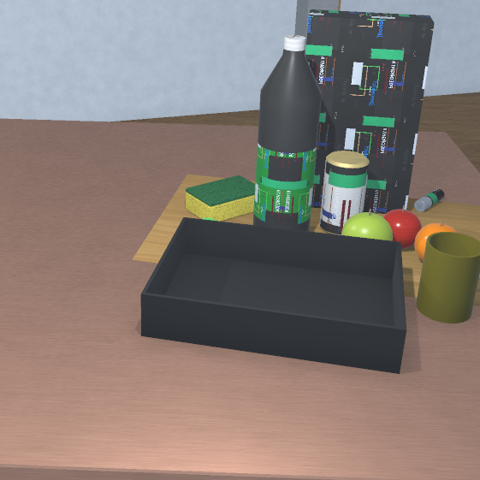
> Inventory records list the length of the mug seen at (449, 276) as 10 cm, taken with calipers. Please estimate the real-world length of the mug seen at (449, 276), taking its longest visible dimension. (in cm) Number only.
10
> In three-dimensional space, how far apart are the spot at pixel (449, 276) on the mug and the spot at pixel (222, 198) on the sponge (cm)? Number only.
33.8
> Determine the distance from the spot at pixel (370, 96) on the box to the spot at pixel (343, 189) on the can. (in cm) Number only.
13.6
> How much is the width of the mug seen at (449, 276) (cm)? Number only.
5.9
